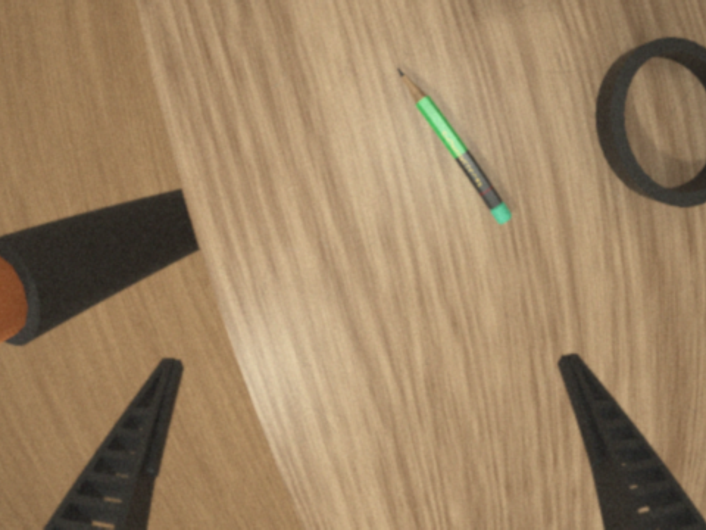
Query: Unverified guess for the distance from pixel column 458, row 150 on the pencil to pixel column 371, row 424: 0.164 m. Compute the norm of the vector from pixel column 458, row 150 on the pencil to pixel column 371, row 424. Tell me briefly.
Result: 0.18 m
